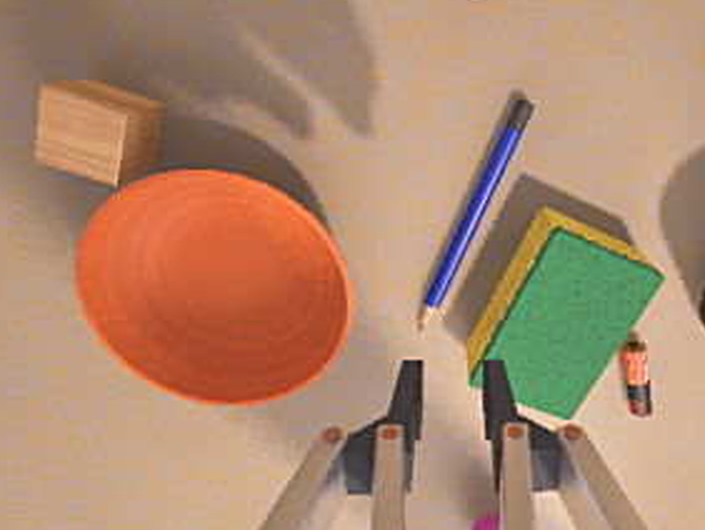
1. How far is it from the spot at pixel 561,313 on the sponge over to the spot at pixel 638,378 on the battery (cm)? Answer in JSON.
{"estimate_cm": 9}
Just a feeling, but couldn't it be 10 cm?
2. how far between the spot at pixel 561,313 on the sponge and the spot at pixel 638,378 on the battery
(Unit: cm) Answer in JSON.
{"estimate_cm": 9}
